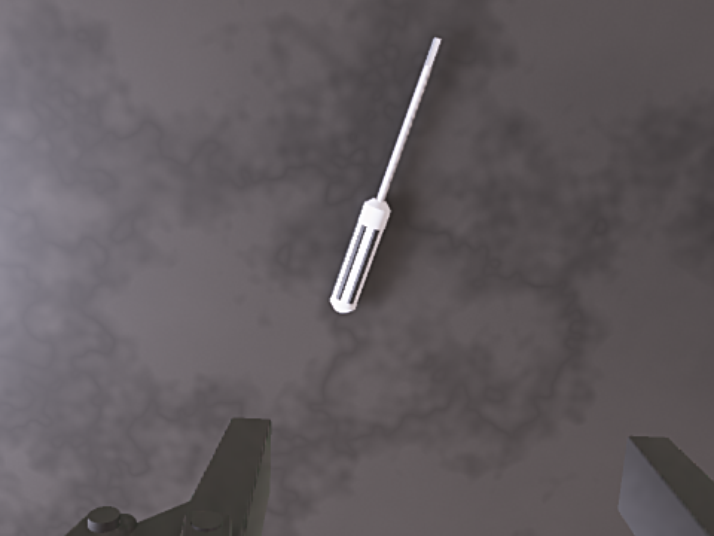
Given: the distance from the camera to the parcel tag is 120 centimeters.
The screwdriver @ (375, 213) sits 28 centimeters from the camera.
